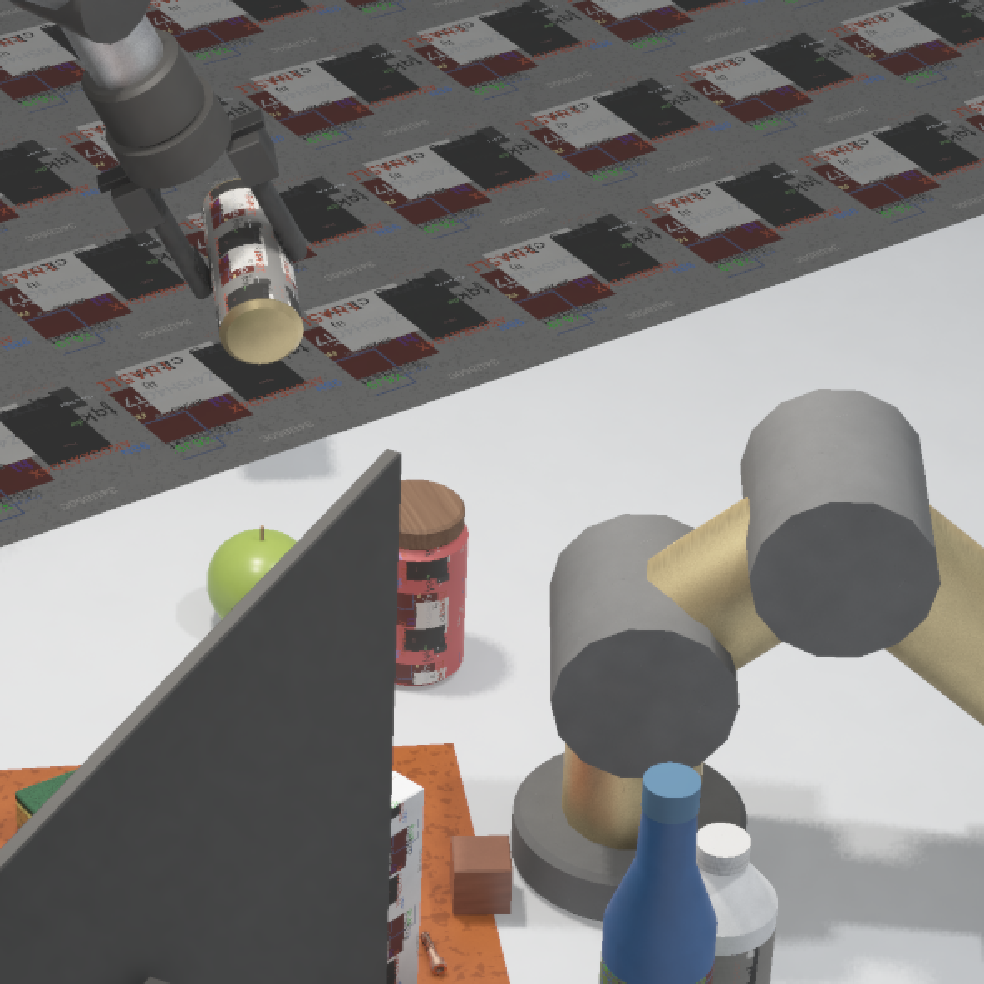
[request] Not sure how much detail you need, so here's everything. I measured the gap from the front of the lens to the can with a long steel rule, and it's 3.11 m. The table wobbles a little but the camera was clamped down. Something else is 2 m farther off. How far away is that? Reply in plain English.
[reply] It works out to 5.11 m.
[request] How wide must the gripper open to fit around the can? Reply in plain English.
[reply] 0.06 m wide.
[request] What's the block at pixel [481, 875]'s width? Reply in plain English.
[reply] 0.04 m
